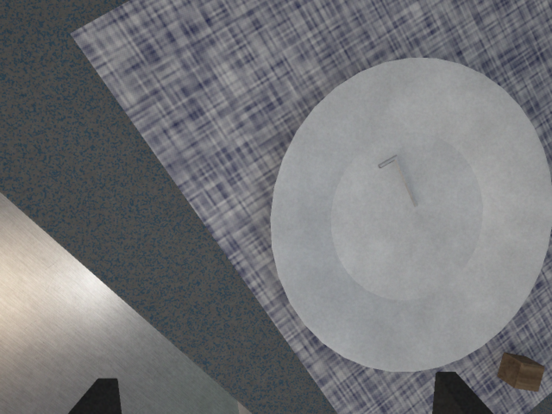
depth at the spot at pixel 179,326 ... 24 cm
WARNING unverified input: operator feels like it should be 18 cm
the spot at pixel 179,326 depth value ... 24 cm
